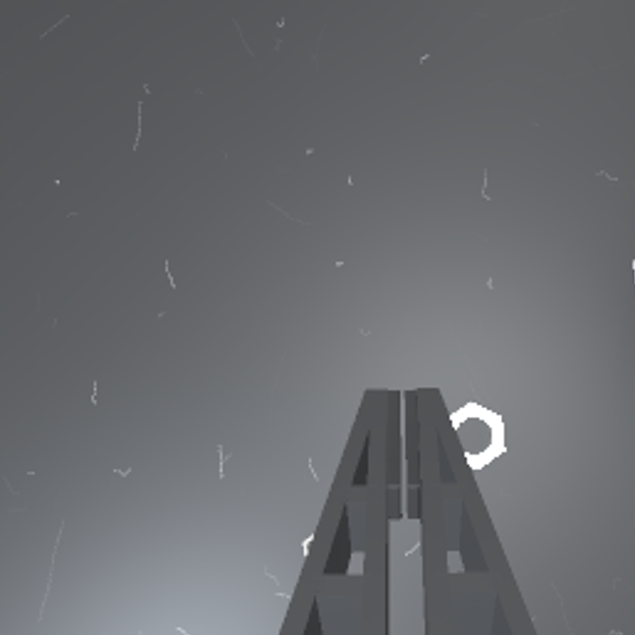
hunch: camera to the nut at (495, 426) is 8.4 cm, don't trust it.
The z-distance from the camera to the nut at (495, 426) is 28.2 cm.
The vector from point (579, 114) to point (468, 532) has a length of 25.5 cm.
